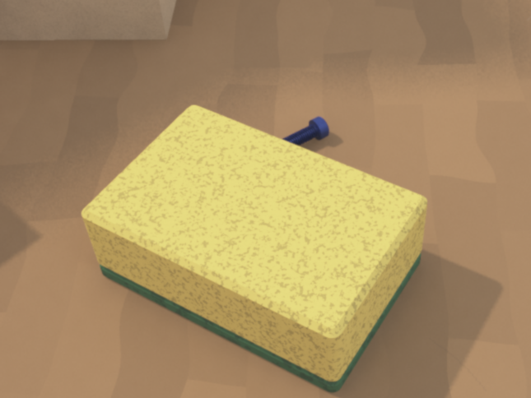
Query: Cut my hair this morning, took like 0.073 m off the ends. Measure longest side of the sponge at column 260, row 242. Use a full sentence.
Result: The overall length of the sponge at column 260, row 242 works out to 0.104 m.
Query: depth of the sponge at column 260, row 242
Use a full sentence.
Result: The range from the camera to the sponge at column 260, row 242 is 0.262 m.
